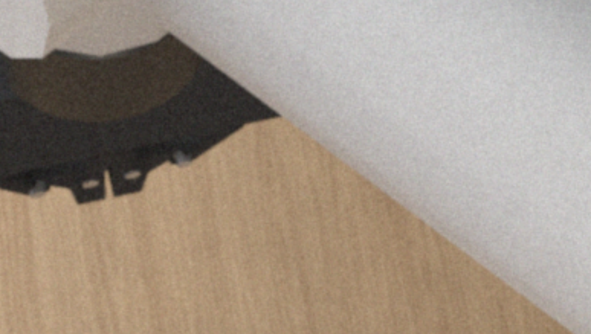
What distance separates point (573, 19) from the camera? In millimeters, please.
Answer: about 371 millimeters
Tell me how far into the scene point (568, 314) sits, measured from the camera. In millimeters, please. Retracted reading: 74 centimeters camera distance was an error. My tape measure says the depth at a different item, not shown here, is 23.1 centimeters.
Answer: about 376 millimeters
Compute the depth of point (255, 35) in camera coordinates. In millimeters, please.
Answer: about 405 millimeters
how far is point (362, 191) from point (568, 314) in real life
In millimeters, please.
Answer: about 722 millimeters
